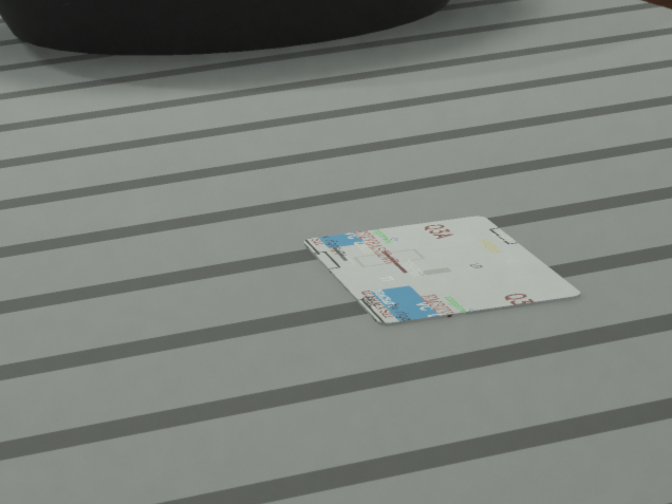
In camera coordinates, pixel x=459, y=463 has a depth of 50.1 centimetres.
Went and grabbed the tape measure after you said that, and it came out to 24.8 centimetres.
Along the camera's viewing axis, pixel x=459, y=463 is 24.8 centimetres out.
